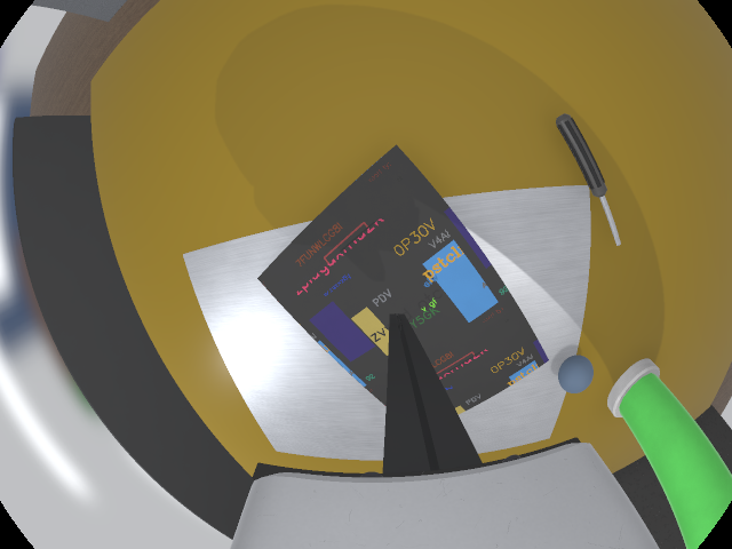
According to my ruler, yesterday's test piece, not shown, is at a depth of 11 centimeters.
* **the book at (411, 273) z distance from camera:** 20.3 centimeters
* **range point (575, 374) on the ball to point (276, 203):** 31.8 centimeters
